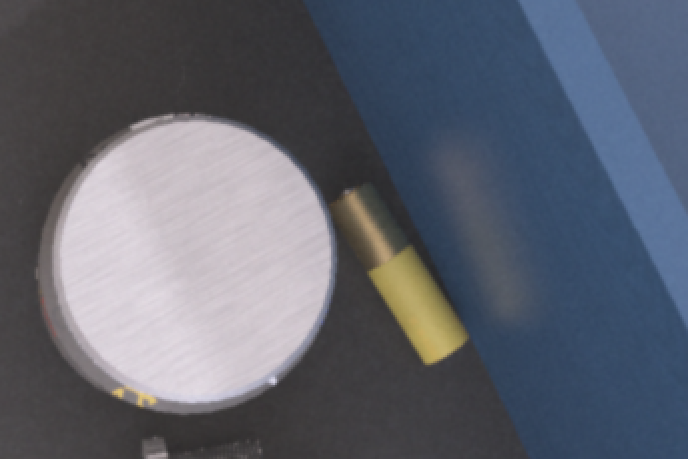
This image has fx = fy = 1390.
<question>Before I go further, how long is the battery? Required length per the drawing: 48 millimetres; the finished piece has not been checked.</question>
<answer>approximately 66 millimetres</answer>
